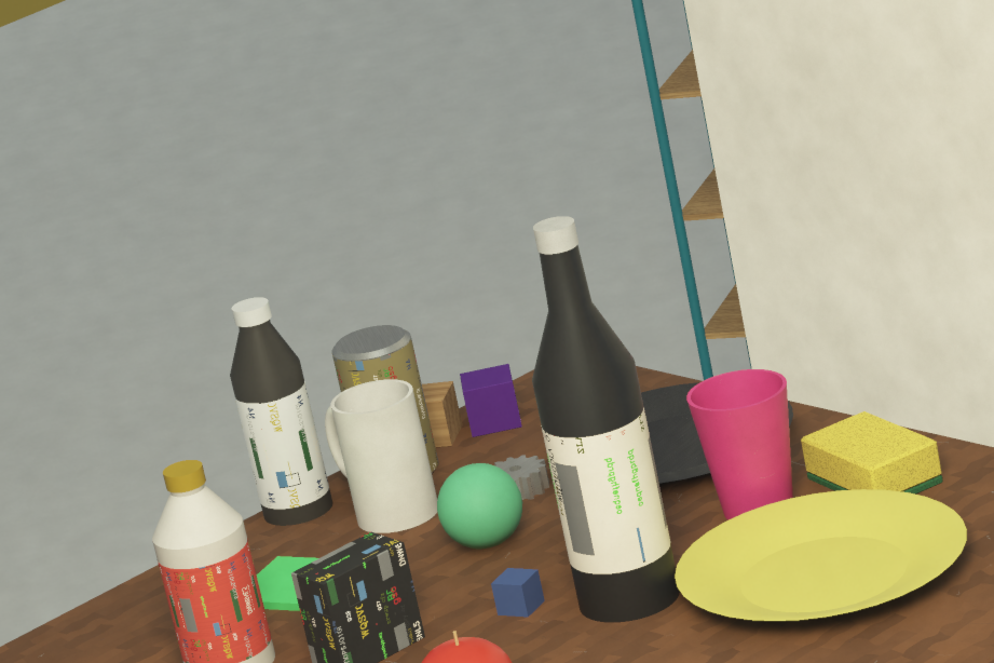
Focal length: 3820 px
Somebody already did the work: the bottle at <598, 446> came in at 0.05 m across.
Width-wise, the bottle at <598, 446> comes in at 0.05 m.
